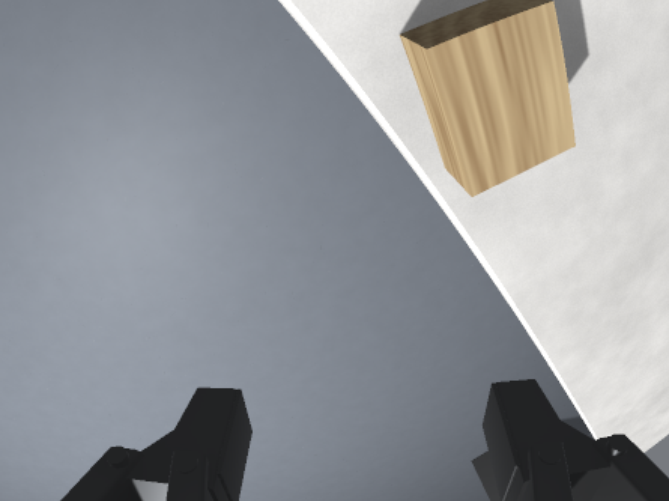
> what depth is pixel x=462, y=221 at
about 18.8 centimeters
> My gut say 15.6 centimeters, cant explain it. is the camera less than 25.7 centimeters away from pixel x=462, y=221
yes
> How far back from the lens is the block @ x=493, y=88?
about 13 centimeters
